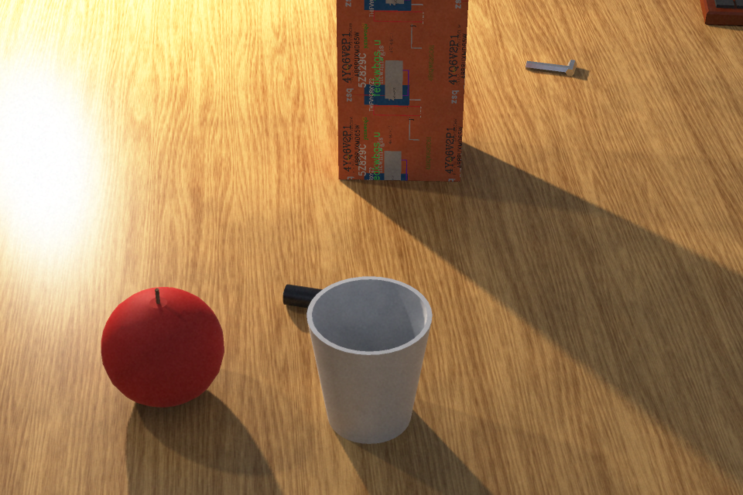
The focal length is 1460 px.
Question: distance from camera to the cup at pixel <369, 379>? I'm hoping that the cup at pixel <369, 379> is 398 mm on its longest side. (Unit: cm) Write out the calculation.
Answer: Actual size ≈ 10.0 cm
Edge pixels: (343, 437), (377, 276)
Size in pixels = √((377 − 343)² + (437 − 276)²) = 165 px
Depth = focal length × actual size ÷ size in pixels = 1460 × 10.0 ÷ 165 = 88.5 cm
